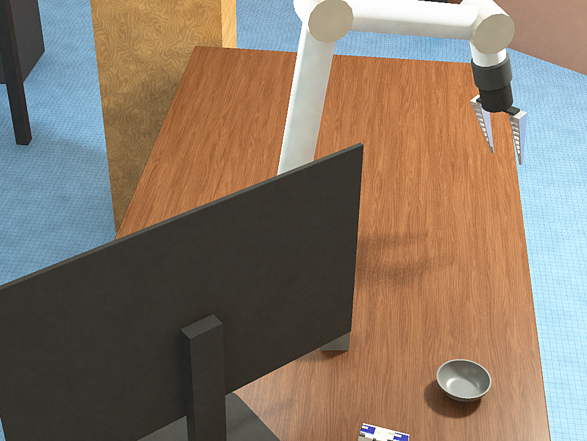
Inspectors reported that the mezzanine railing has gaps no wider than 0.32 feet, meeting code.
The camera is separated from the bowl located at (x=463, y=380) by 6 feet.
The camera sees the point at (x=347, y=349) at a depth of 6 feet.
